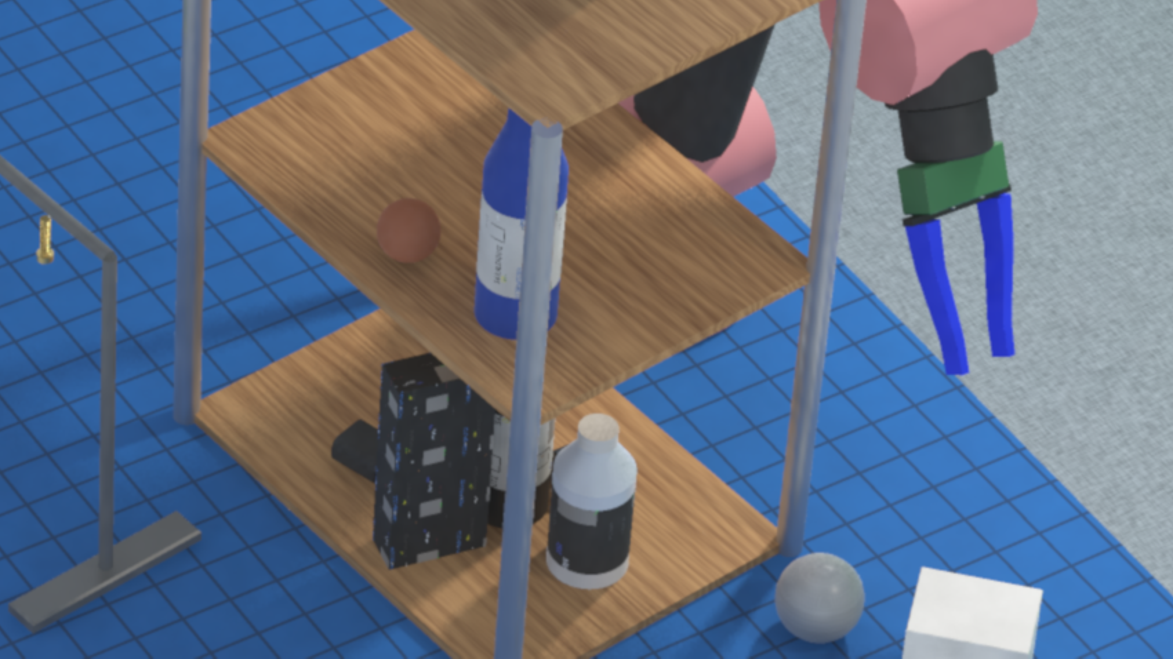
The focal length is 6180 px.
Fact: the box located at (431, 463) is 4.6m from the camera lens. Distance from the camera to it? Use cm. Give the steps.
Distance from the camera = 460.0 cm (given)
So the depth is 460.0 cm.
